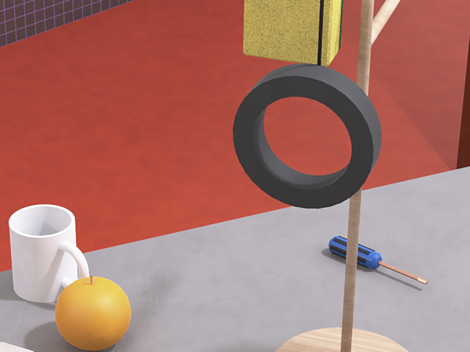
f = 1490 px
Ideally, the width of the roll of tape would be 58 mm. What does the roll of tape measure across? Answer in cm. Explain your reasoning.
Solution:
Distance ~ 110.0 cm
Edge pixels: (247, 94), (367, 177)
Apparent span = sqrt((367 - 247)**2 + (177 - 94)**2) = 146 px
Real span = distance * apparent span / focal length = 110.0 * 146 / 1490 = 10.8 cm
